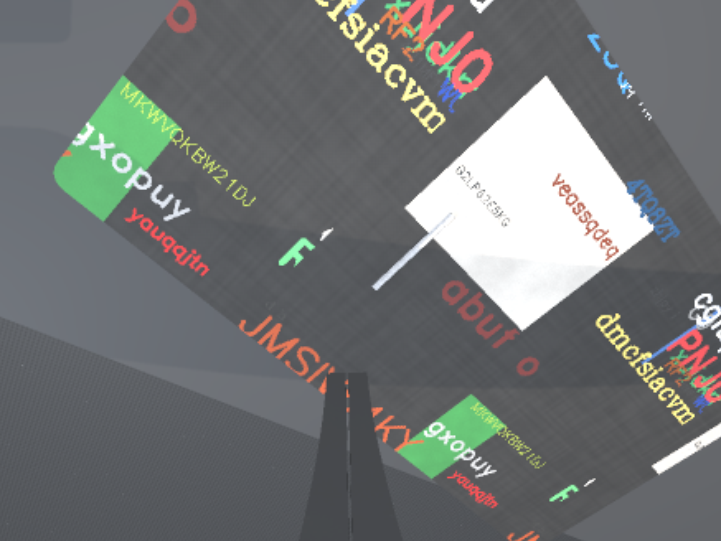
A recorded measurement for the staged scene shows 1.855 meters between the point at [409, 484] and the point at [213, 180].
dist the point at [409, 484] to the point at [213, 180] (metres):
1.855
